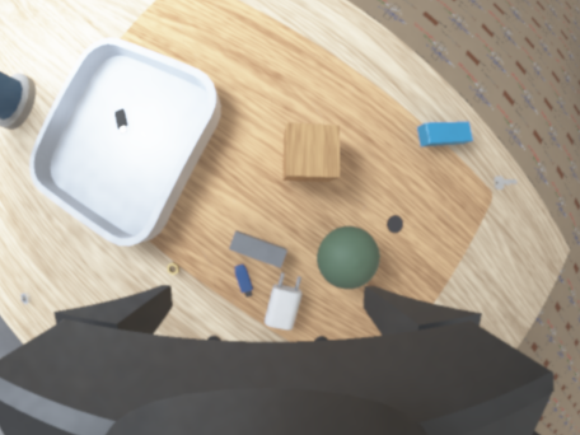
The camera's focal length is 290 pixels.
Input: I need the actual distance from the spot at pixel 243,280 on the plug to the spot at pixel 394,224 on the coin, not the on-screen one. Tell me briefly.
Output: 189 mm or so.
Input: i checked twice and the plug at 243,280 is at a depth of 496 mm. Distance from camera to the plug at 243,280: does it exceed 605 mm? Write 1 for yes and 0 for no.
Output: 0
